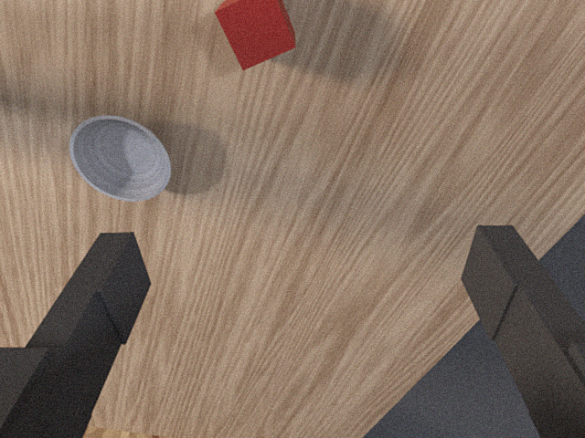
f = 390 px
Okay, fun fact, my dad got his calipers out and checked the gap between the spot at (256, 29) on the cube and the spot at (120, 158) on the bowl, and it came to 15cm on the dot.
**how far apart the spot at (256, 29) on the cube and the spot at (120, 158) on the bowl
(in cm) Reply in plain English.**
15 centimetres

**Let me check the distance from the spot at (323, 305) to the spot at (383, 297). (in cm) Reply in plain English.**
I get 6.2 centimetres.

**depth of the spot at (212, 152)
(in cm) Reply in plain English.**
29.8 centimetres from the camera.

